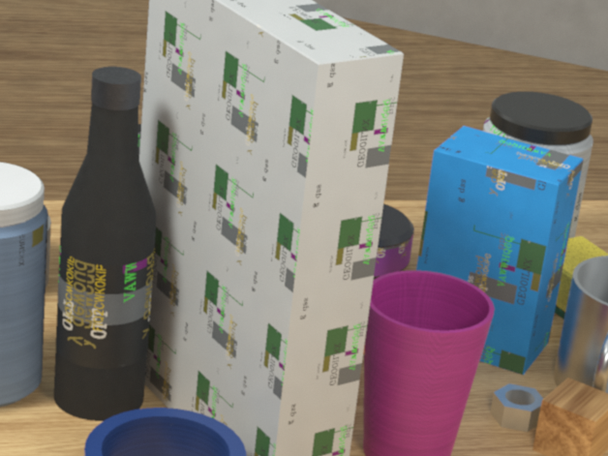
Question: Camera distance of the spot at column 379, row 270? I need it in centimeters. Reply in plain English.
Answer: Approximately 132.9 cm.

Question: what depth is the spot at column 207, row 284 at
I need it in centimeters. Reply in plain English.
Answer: That's 105.8 cm.

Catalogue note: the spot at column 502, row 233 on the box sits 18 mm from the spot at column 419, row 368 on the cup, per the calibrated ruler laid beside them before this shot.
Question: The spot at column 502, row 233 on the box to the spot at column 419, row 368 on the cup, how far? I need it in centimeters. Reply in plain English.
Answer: That 18 mm doesn't fit this picture. I'd estimate 18.2 cm.

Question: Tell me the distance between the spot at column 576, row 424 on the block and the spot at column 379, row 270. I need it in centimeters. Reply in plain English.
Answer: Around 27.3 cm.

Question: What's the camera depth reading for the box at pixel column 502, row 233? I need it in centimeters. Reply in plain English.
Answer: 118.8 cm, roughly.

